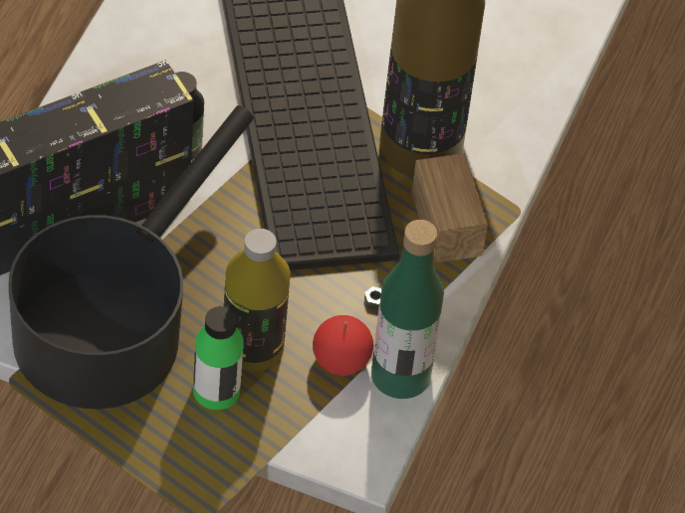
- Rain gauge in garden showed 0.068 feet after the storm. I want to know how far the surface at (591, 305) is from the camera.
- 13.6 feet
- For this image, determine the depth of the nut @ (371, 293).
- 10.4 feet
